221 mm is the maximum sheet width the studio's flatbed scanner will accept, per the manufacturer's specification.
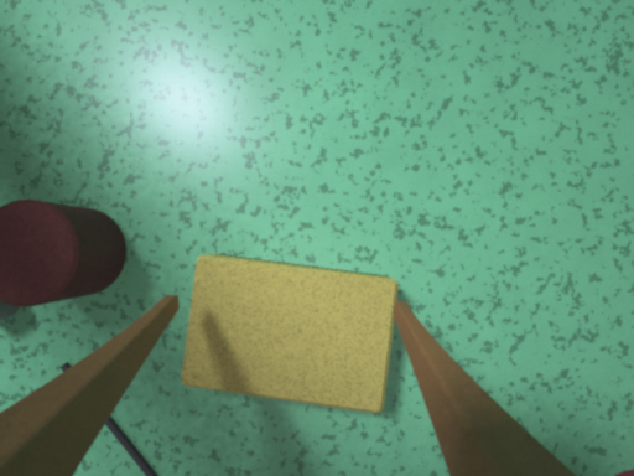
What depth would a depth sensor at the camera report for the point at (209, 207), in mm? 193
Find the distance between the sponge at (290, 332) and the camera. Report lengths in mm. 165
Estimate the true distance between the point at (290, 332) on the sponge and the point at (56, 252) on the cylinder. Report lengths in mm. 114
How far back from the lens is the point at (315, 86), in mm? 193
